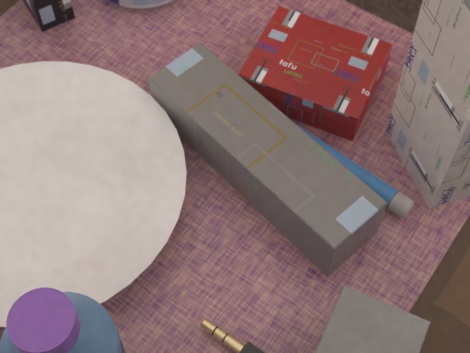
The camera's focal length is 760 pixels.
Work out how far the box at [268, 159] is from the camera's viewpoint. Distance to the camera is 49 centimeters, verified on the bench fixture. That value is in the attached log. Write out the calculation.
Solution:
Depth = 49.0 cm (your figure)
There's nothing to calculate: the depth is 49.0 cm.
